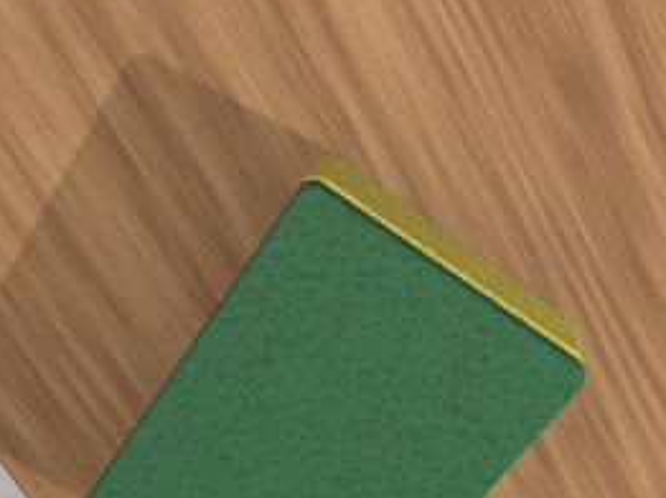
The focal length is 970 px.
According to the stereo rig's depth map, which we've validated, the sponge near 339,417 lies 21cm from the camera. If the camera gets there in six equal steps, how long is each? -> Going by the figure you gave, it's 3.5cm.
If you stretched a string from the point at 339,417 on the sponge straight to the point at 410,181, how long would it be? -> The vector from the point at 339,417 on the sponge to the point at 410,181 has a length of 5.4cm.
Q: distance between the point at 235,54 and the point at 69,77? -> Going straight from the point at 235,54 to the point at 69,77 covers 3.9cm.
